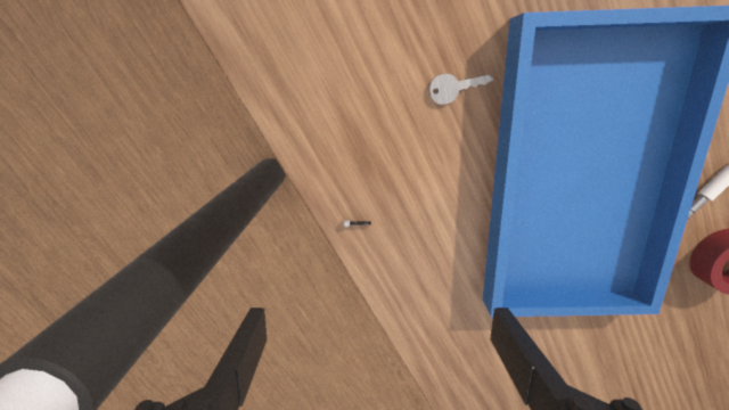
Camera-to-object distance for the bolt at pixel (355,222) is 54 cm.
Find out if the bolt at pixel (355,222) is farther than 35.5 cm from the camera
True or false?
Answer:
True
